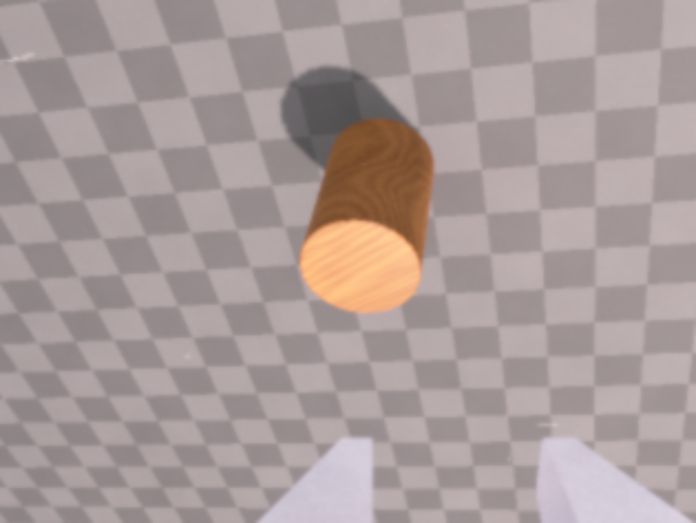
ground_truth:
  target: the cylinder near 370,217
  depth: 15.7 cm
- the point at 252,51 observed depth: 17.9 cm
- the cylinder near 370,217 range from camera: 15.7 cm
